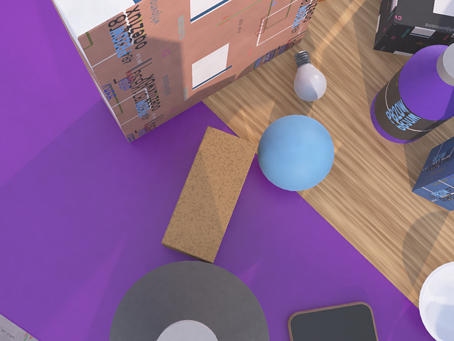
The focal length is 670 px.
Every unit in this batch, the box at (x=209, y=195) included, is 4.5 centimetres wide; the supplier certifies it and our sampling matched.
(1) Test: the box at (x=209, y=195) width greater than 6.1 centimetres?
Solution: no
